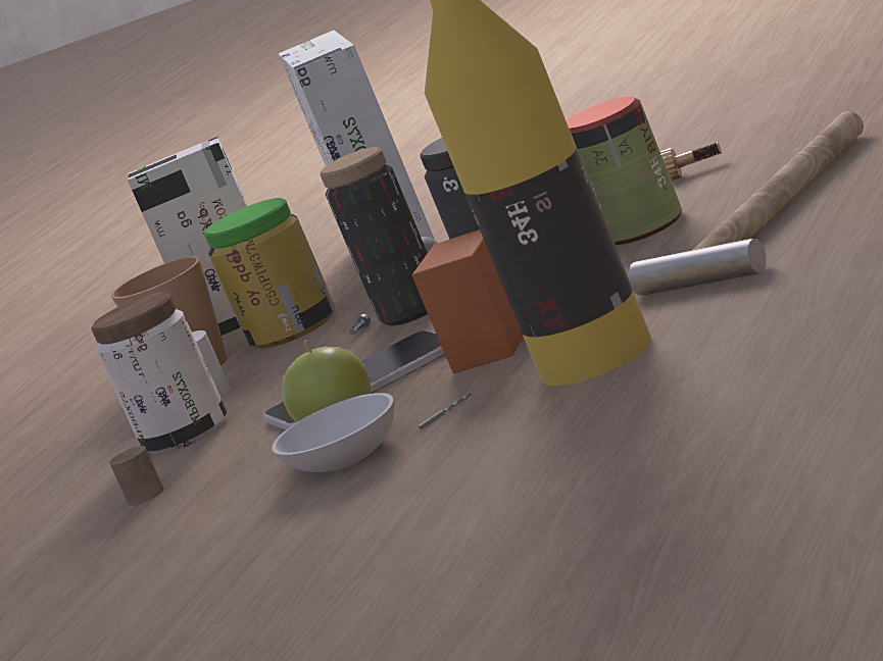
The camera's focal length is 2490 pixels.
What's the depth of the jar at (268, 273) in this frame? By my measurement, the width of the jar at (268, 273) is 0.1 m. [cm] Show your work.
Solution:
Real size = 10.0 cm (from the question)
Opposite edges: (224, 292), (313, 254)
Size in pixels = sqrt((313 - 224)**2 + (292 - 254)**2) = 97 px
Depth = focal length * real size / size in pixels = 2490 * 10.0 / 97 = 256.7 cm
